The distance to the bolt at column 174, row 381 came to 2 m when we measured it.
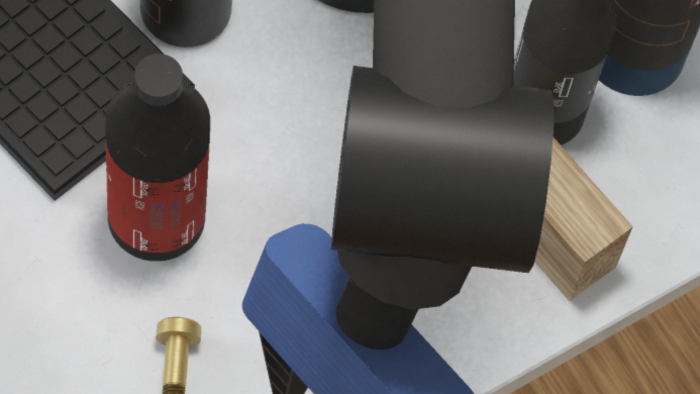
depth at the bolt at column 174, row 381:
2 m.
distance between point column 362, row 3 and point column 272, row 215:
0.2 m.
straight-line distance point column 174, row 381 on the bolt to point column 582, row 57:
0.4 m.
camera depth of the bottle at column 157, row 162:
1.9 m.
